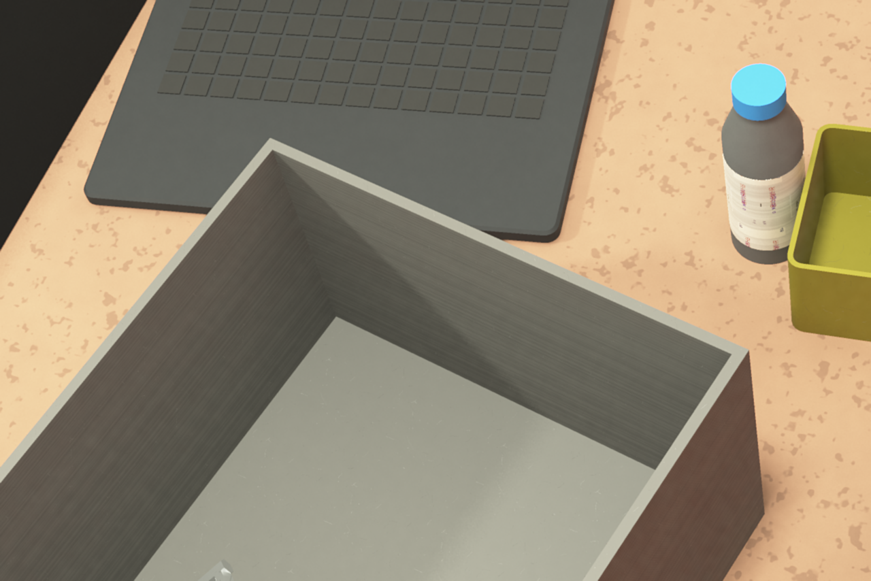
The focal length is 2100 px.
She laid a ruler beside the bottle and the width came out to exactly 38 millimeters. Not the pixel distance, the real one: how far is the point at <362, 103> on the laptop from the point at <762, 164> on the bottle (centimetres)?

25.5 centimeters

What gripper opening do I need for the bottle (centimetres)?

3.8 centimeters

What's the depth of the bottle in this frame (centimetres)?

99.1 centimeters

